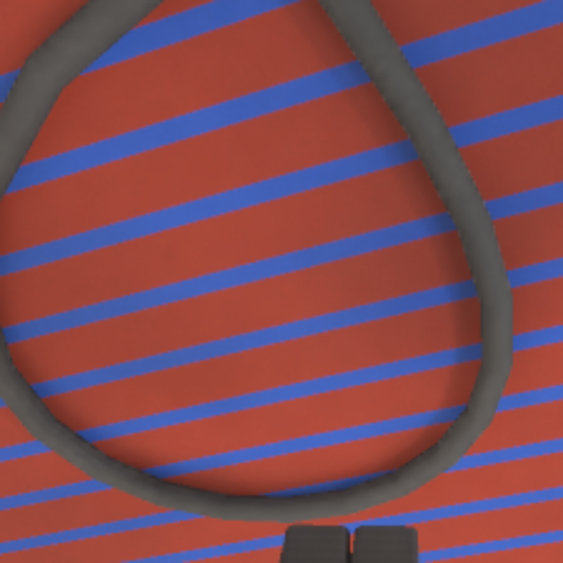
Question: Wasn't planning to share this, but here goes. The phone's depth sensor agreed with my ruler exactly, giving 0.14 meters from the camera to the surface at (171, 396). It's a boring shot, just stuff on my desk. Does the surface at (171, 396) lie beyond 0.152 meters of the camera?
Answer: nope

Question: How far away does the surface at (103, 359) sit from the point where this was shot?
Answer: about 0.139 meters

